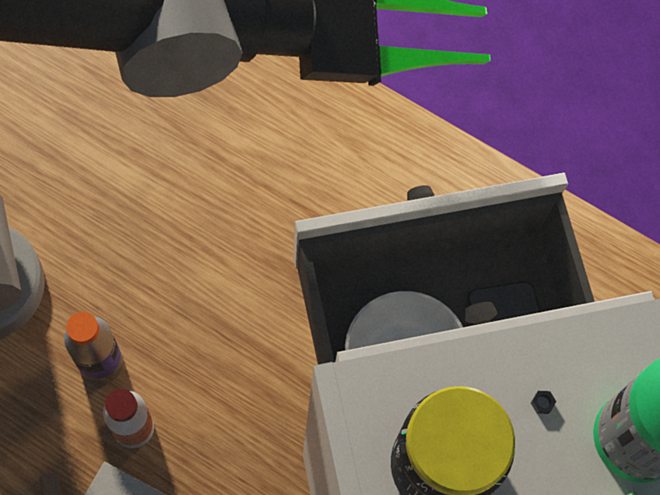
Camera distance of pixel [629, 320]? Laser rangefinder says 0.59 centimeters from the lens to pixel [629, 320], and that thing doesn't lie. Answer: That 0.59 centimeters doesn't fit this picture. I'd estimate 93.4 centimeters.
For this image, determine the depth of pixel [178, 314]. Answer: Around 130.5 centimeters.
